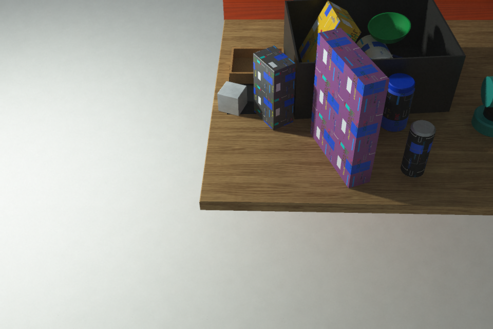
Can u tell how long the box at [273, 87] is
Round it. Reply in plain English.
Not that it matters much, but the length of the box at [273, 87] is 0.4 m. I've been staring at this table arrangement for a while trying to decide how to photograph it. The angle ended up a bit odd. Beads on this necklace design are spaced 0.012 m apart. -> The span of the box at [273, 87] along its longest direction is 0.4 m.
